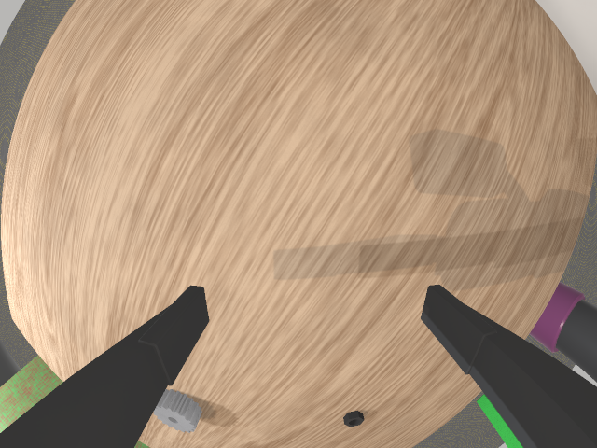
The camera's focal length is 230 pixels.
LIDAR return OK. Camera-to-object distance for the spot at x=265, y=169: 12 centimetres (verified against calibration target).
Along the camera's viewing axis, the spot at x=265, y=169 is 12 centimetres out.
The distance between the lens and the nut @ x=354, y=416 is 14.8 centimetres.
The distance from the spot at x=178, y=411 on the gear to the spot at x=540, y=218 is 34.7 centimetres.
